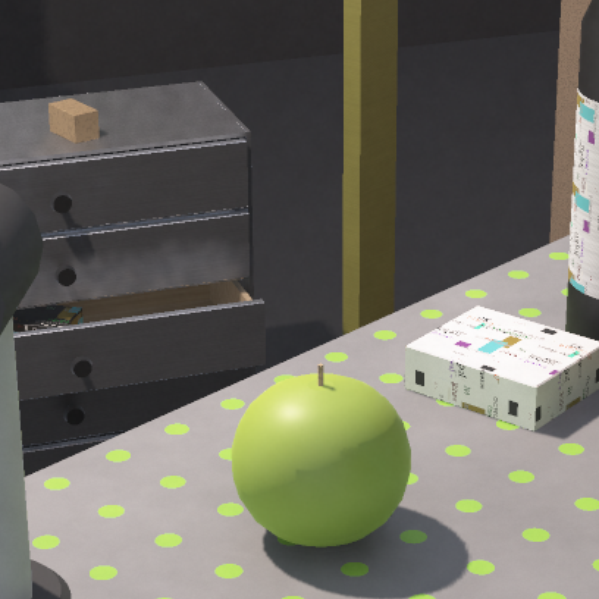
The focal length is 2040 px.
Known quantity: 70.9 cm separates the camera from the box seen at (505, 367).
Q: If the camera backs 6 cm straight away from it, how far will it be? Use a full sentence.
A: That would be 76.9 cm.
